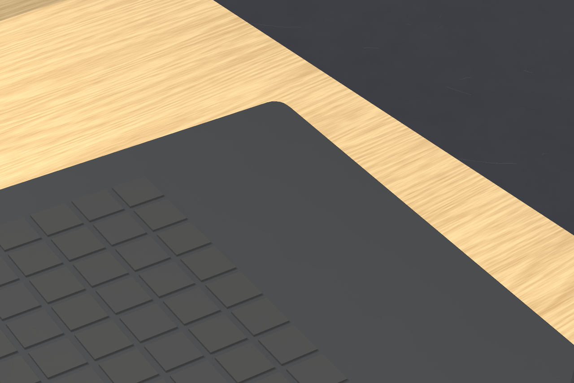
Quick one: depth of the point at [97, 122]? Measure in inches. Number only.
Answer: 28.7
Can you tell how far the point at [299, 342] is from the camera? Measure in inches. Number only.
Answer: 23
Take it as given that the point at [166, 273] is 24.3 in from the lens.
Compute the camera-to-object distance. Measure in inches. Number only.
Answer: 24.3
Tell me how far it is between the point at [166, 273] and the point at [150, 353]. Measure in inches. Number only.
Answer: 1.8
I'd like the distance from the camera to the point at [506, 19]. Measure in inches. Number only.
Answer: 82.1
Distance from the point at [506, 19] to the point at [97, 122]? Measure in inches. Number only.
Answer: 56
